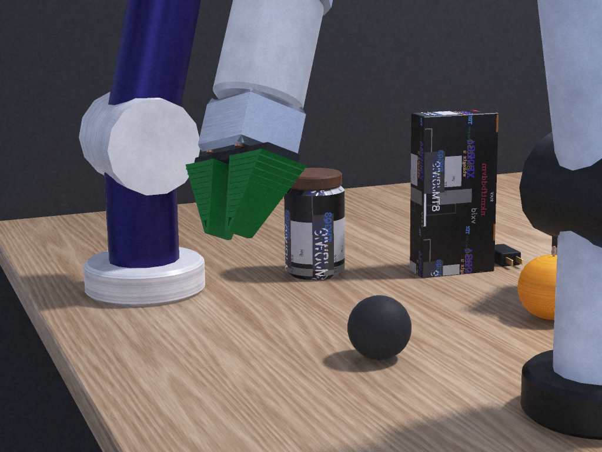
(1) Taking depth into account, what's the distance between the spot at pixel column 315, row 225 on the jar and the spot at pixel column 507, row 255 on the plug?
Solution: That's roughly 234 millimetres.
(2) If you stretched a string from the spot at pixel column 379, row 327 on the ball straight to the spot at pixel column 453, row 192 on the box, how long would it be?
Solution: Looks like 315 millimetres.
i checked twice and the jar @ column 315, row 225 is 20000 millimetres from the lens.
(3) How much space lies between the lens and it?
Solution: I think there's been a mix-up: it looks like 1194 millimetres, not 20000 millimetres.
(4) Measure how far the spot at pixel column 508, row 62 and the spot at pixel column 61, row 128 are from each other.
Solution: Around 740 millimetres, point to point.
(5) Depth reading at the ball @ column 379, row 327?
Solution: The depth is 932 millimetres.
